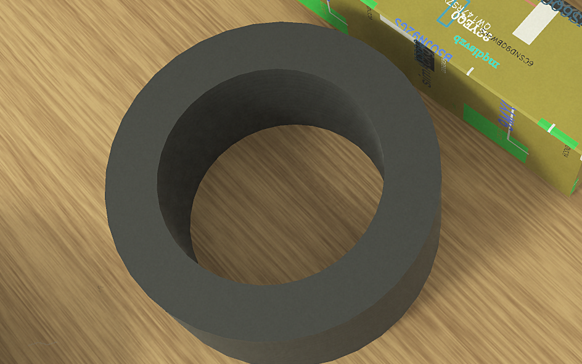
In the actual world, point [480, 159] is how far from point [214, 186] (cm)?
It's about 10 cm.

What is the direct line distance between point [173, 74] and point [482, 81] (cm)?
roughly 10.5 cm

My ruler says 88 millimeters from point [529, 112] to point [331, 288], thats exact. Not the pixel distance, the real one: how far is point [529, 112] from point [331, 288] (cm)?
It's 8.8 cm.

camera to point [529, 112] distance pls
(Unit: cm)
The camera is 32.9 cm from point [529, 112].

